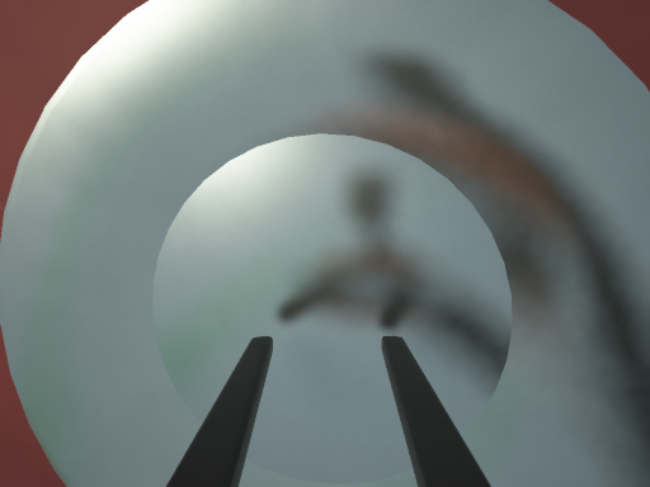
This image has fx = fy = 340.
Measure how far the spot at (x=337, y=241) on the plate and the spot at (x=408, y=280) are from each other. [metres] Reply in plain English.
The segment joining the spot at (x=337, y=241) on the plate and the spot at (x=408, y=280) has a length of 0.029 m.
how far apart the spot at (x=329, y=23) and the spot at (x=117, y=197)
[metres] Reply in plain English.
Going straight from the spot at (x=329, y=23) to the spot at (x=117, y=197) covers 0.093 m.
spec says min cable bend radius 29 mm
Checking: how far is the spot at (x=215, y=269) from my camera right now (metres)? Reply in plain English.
Seen from the camera, the spot at (x=215, y=269) lies at a depth of 0.13 m.
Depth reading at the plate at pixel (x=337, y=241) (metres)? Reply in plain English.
The range from the camera to the plate at pixel (x=337, y=241) is 0.123 m.
